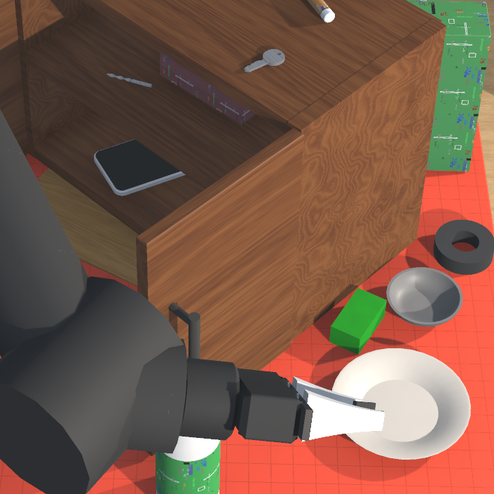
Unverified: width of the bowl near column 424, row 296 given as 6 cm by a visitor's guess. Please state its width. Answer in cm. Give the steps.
Depth ≈ 178.1 cm
Edges: (387, 296), (462, 296)
Size in pixels = 462 - 387 = 75 px
Focal length ≈ 1640 px
Real size = depth * size in pixels / focal length = 178.1 * 75 / 1640 = 8.1 cm
